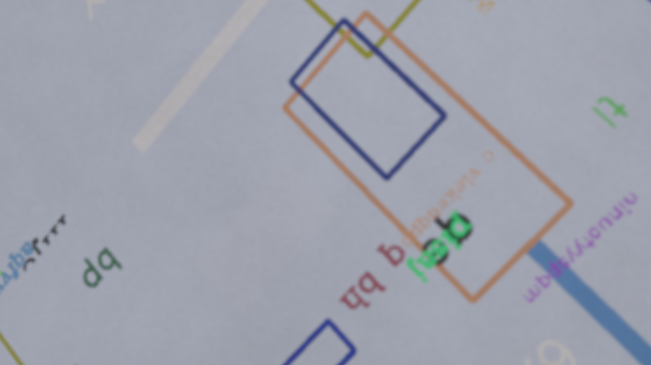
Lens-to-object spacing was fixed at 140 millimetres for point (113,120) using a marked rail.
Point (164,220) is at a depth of 135 millimetres.
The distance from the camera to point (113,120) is 140 millimetres.
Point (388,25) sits 123 millimetres from the camera.
